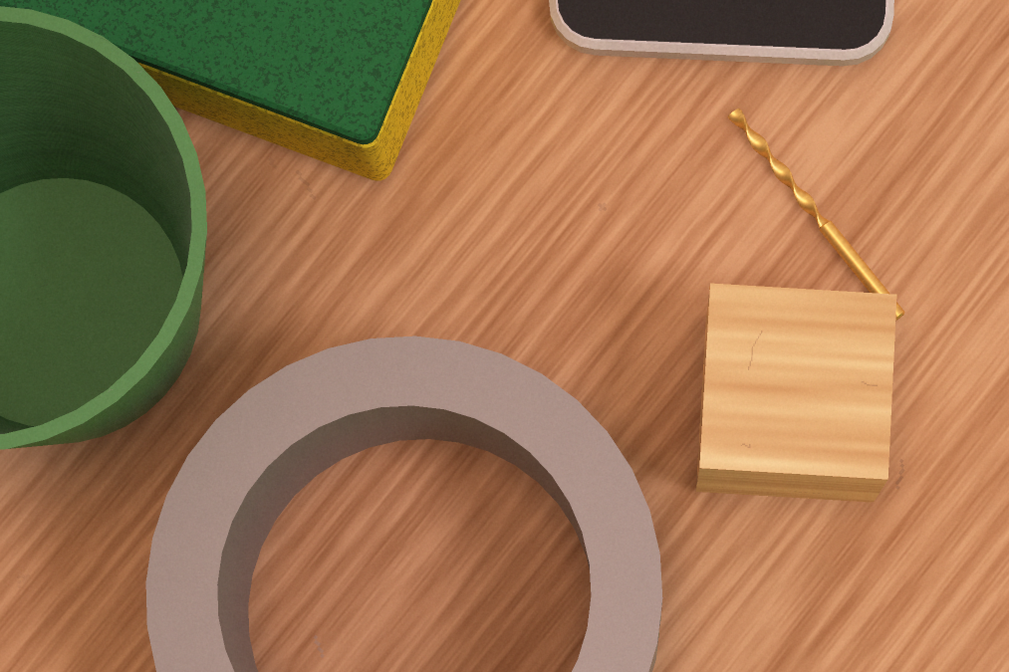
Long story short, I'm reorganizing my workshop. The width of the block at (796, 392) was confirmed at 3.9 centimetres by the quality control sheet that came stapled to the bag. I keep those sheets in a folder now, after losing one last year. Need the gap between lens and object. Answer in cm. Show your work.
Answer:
Real size = 3.9 cm (your figure)
Opposite edges: (703, 387), (892, 398)
Size in the image = √((892 − 703)² + (398 − 387)²) = 189 px
Focal length ≈ 2950 px
Distance = focal length × real size ÷ size in the image = 2950 × 3.9 ÷ 189 = 60.9 cm
